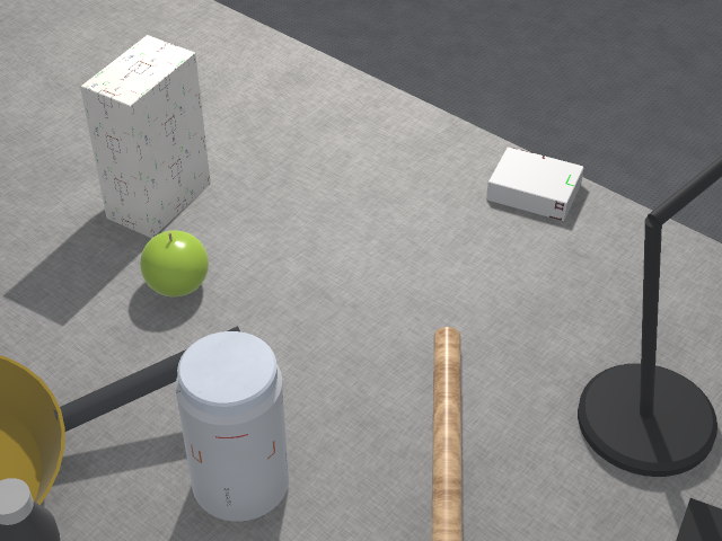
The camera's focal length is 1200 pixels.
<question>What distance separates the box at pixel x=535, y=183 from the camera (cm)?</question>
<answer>approx. 125.9 centimeters</answer>
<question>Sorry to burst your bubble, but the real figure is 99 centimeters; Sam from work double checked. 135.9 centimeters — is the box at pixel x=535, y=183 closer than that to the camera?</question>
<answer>yes</answer>
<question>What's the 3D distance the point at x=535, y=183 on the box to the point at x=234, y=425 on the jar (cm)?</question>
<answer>approx. 39.4 centimeters</answer>
